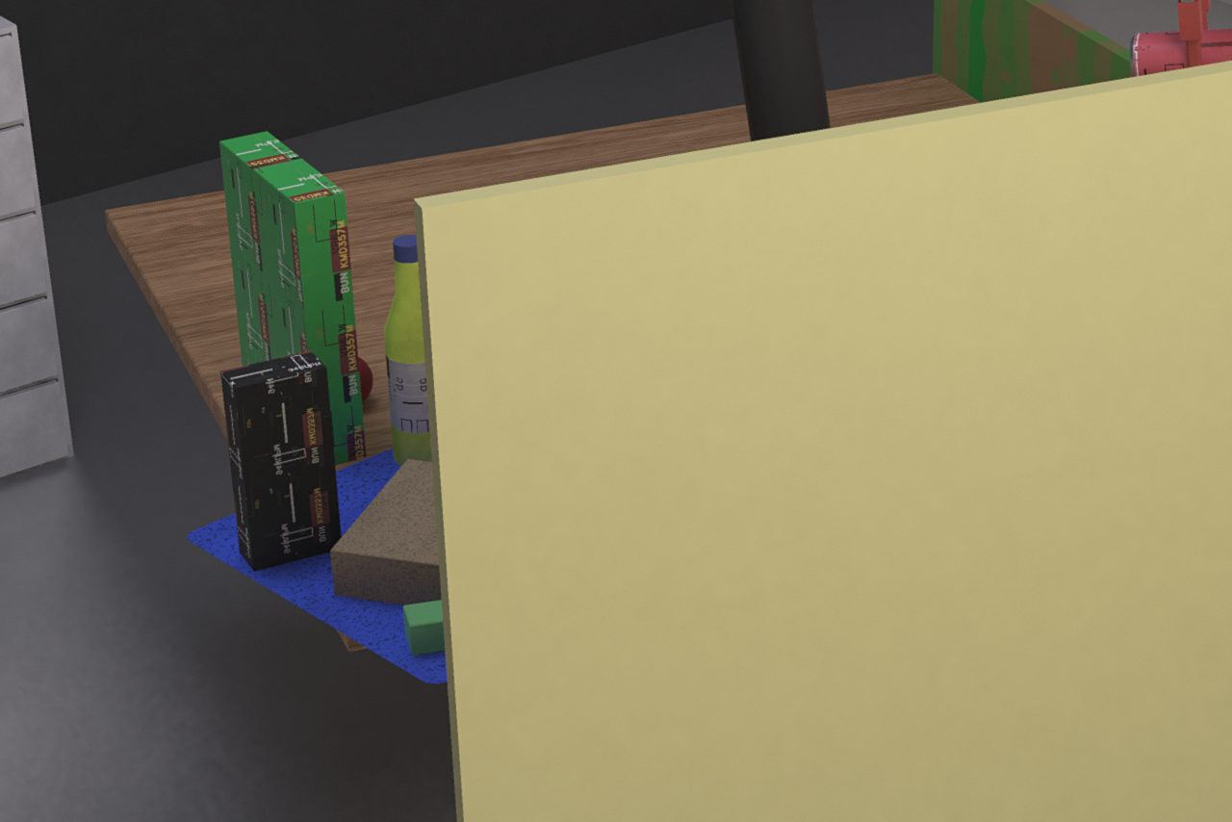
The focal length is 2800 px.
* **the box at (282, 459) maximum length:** 0.2 m
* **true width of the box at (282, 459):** 0.1 m
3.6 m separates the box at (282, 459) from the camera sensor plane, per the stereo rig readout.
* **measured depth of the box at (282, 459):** 3.6 m
